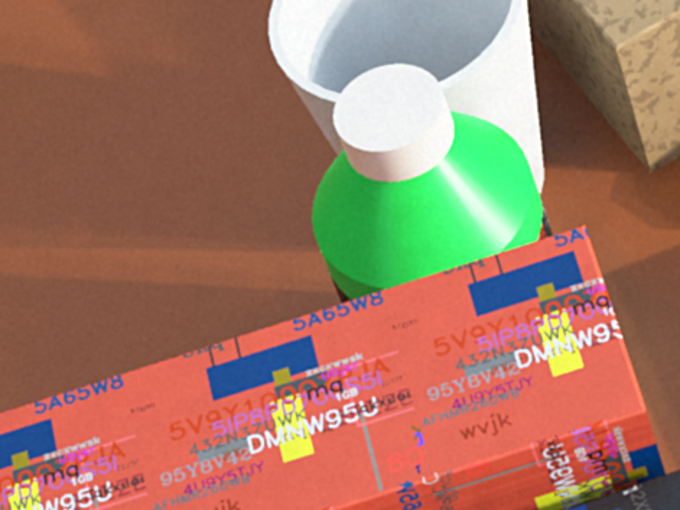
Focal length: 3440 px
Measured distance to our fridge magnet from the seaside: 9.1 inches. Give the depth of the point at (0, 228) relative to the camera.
Depth: 43.4 inches.
